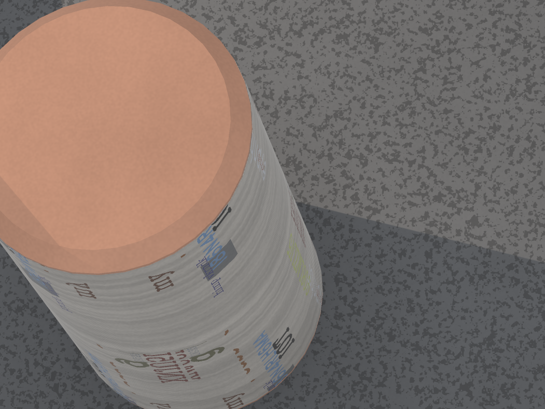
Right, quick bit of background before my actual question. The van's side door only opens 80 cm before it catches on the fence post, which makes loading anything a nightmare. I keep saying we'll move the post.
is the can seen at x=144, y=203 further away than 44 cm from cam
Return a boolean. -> true
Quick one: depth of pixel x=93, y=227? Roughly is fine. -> 57 cm
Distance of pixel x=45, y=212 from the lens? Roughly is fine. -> 58 cm
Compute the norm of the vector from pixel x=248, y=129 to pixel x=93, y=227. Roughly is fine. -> 4 cm
